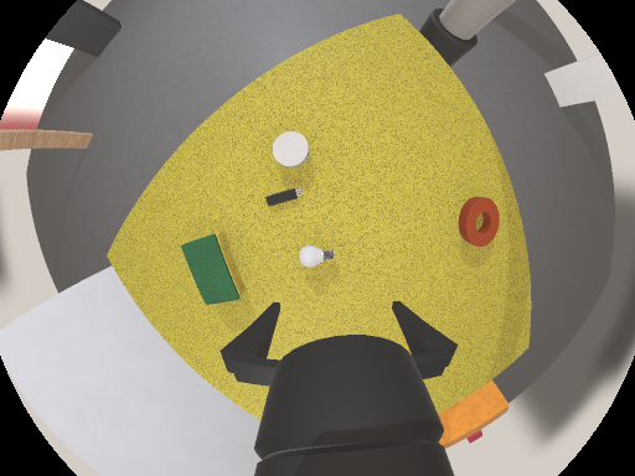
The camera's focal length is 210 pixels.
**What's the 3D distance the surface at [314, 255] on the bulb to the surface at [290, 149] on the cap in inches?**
They're about 5 inches apart.

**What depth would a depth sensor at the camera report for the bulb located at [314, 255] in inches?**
9.7 inches or so.

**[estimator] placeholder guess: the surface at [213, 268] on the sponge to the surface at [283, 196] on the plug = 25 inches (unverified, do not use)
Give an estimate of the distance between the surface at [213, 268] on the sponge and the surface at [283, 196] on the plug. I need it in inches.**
It comes to 5.1 inches.

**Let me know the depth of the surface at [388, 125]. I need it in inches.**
9 inches or so.

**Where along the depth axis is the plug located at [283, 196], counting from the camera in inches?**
9.8 inches from the camera.

